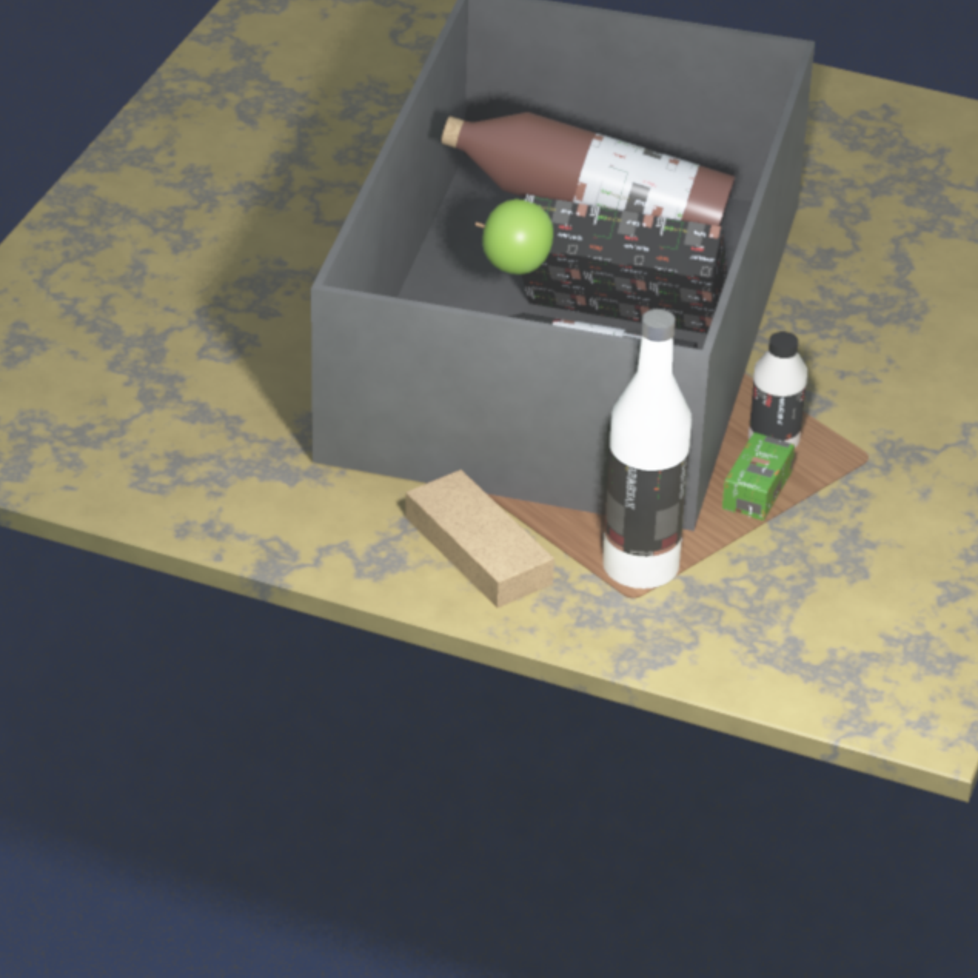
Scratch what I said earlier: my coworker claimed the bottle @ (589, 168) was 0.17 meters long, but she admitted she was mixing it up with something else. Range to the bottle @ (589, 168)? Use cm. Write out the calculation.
Physical span ≈ 31.1 cm
Opposite edges: (446, 130), (722, 215)
Span in pixels = √((722 - 446)² + (215 - 130)²) = 289 px
Focal length ≈ 3340 px
Distance = focal length · physical span / span in pixels = 3340 · 31.1 / 289 = 359.4 cm
